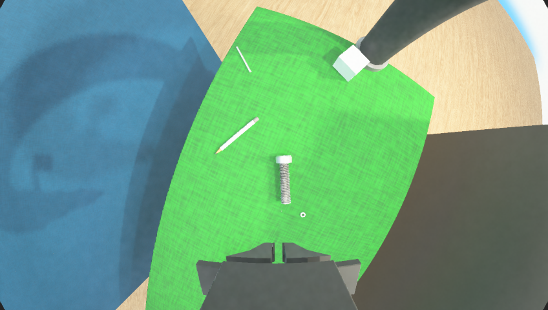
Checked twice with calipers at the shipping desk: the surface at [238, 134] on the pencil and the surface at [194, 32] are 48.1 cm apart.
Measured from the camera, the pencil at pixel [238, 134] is 34.4 cm away.
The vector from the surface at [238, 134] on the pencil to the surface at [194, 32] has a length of 48.1 cm.
